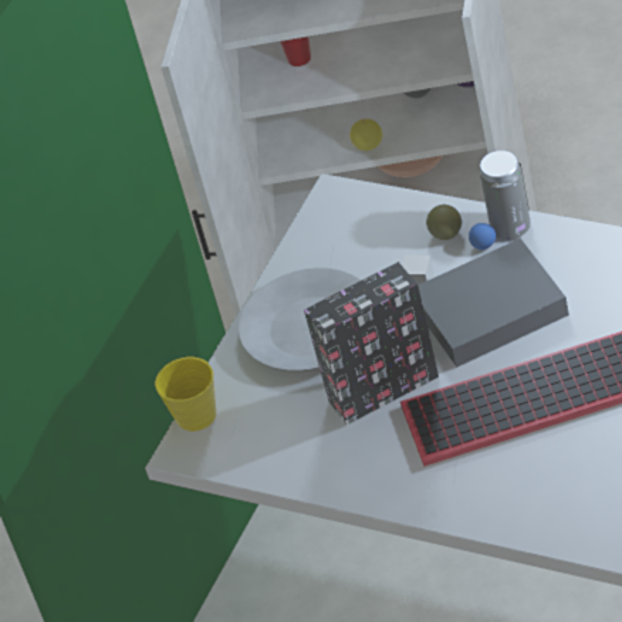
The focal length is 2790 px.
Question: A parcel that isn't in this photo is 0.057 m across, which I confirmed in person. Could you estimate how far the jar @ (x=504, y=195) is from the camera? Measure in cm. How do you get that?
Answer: Real span ≈ 6.4 cm
Endpoints: (484, 199), (524, 191)
Span in pixels = √((524 − 484)² + (199 − 191)²) = 41 px
Distance from the camera = focal length × real span ÷ span in pixels = 2790 × 6.4 ÷ 41 = 435.5 cm
